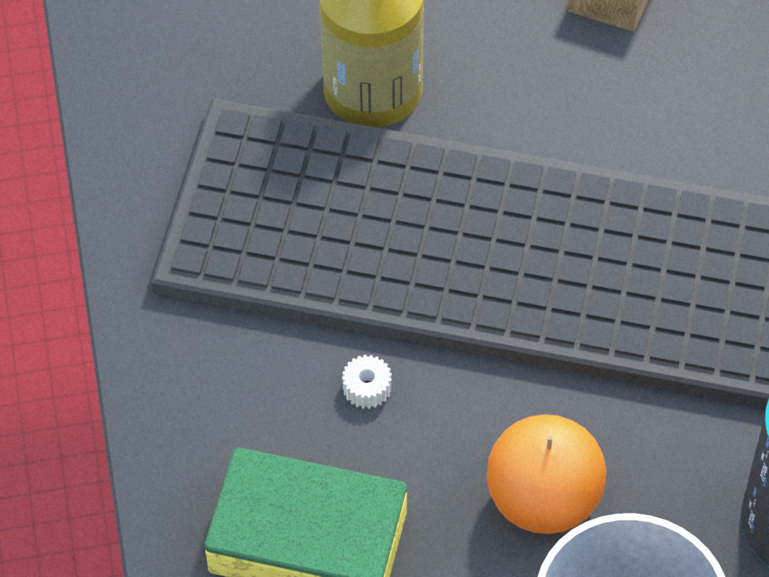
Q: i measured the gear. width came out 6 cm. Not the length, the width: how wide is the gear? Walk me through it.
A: Physical size: about 6.0 cm, as given
Answer: 6.0 cm
